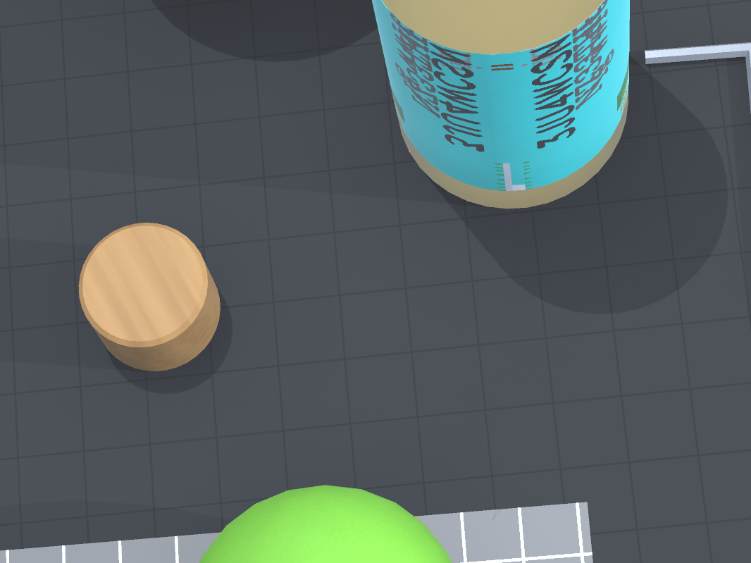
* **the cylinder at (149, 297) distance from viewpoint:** 712 millimetres
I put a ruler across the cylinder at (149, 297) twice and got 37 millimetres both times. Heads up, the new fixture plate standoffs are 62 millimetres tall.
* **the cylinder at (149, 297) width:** 37 millimetres
